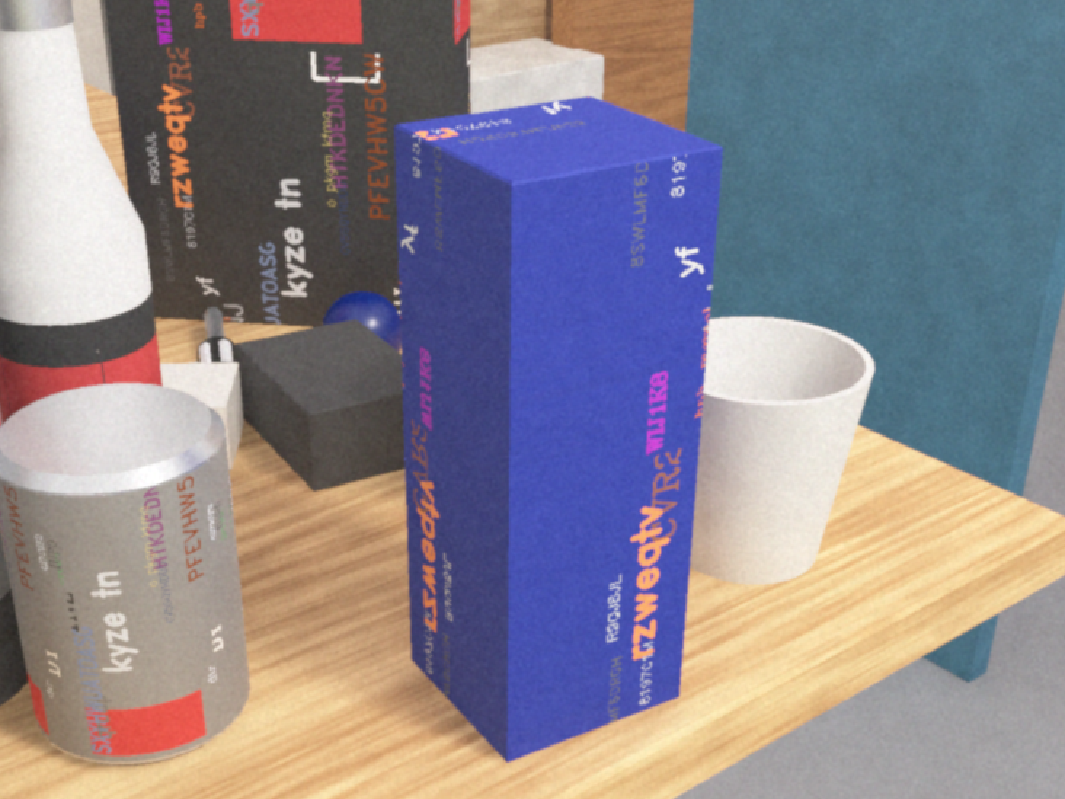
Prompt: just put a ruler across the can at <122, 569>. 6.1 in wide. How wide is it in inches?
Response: 6.1 in

